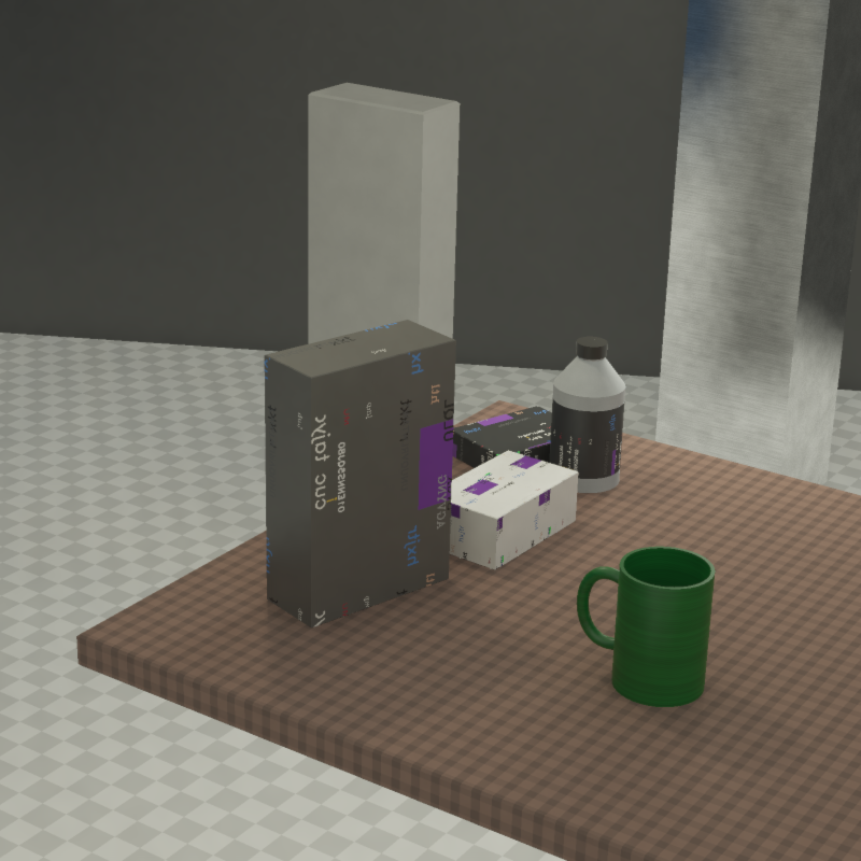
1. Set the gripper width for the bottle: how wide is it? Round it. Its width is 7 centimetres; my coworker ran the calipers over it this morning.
7 centimetres
